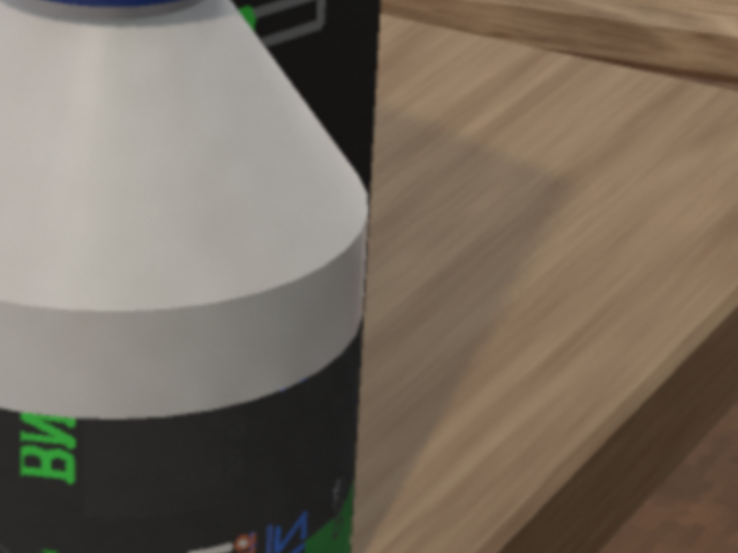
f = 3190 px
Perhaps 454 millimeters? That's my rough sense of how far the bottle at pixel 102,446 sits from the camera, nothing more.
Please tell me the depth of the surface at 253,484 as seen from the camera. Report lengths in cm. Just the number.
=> 39.1
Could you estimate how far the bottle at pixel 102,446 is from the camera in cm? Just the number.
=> 38.1
